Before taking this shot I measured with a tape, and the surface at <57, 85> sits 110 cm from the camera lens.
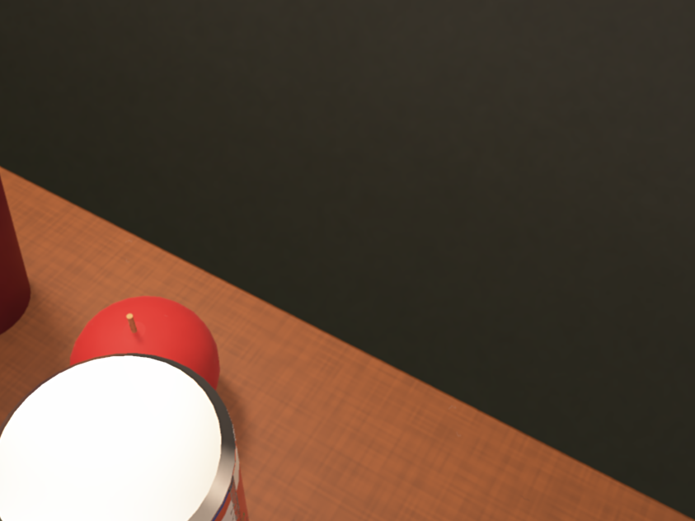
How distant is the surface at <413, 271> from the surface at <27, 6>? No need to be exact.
61 cm
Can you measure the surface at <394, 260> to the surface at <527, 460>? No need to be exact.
60 cm
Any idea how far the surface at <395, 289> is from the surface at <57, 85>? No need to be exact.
57 cm
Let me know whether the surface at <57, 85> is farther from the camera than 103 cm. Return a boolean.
True
